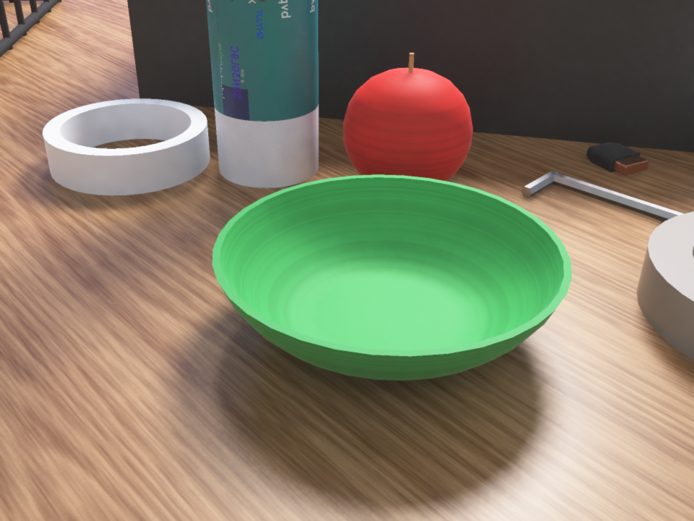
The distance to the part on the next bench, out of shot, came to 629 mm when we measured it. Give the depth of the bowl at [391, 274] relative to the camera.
351 mm

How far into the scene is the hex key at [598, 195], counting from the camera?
429 mm

